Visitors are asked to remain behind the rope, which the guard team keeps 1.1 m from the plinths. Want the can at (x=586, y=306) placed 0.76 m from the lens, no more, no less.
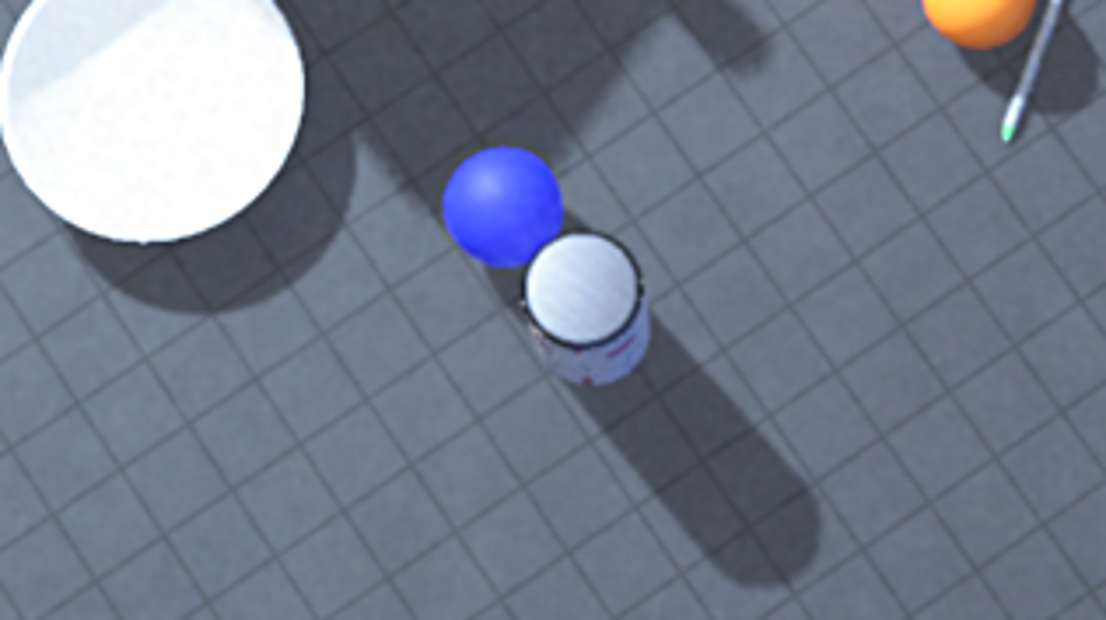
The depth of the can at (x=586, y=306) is 1.66 m.
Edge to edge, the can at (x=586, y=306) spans 0.06 m.
